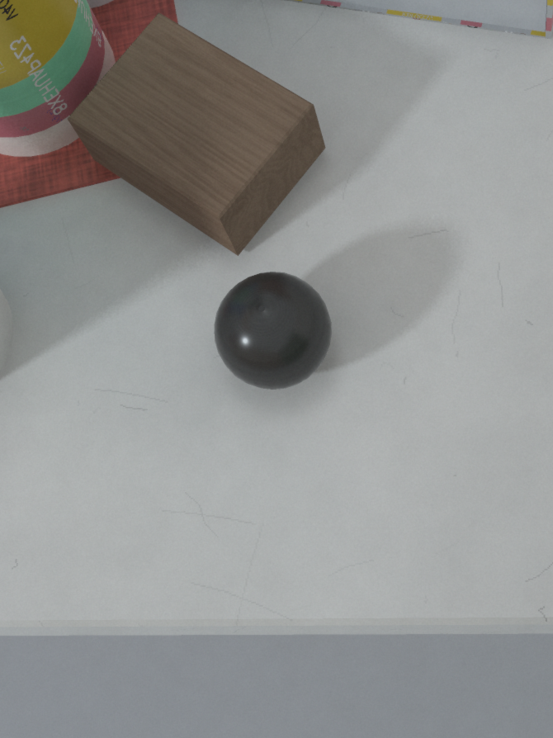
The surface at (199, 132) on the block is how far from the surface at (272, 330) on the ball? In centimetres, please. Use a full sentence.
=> The surface at (272, 330) on the ball and the surface at (199, 132) on the block are 8.3 centimetres apart.
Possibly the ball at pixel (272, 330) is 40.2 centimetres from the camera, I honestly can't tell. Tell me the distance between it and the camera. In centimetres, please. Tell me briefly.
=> The depth of the ball at pixel (272, 330) is 38.8 centimetres.
